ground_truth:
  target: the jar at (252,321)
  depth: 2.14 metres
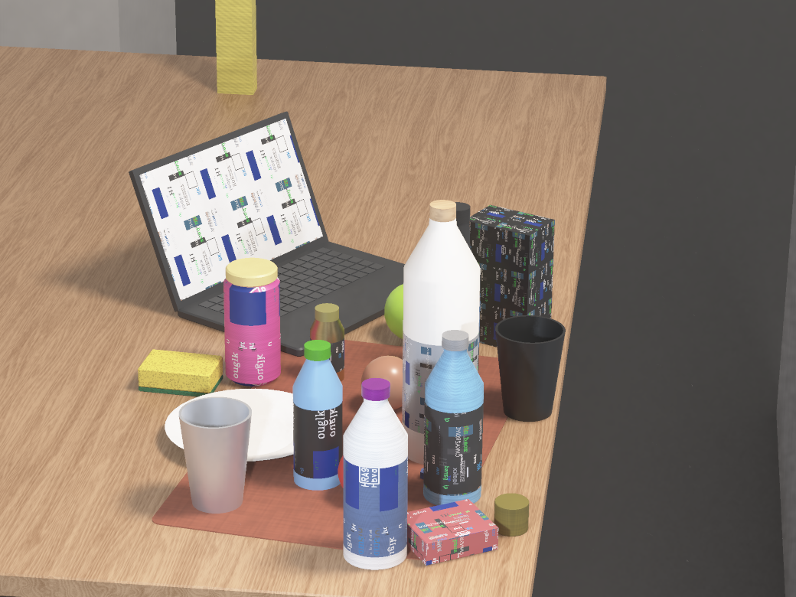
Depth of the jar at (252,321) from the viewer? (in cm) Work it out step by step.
Depth: about 214.0 cm (your figure)
There's nothing to calculate: the depth is 214.0 cm.
